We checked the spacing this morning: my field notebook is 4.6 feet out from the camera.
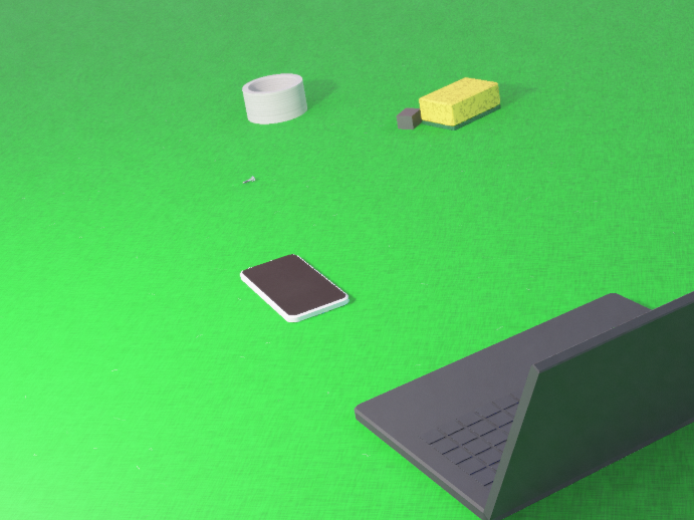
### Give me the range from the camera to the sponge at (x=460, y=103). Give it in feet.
5.8 feet.

